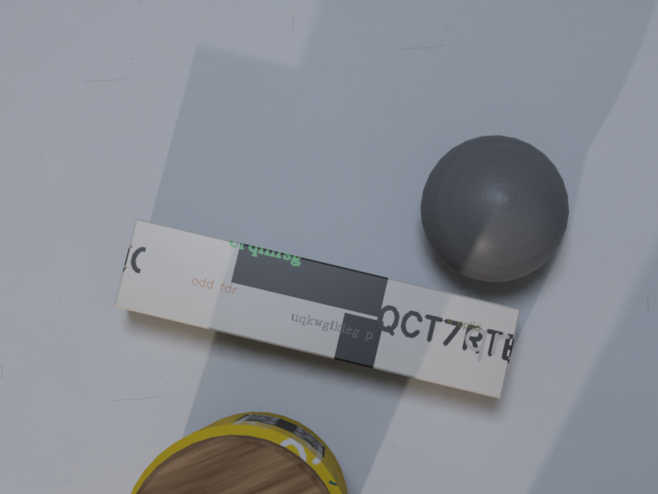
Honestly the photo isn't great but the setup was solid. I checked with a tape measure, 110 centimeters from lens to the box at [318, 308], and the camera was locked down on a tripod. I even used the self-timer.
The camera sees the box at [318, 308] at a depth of 110 centimeters.
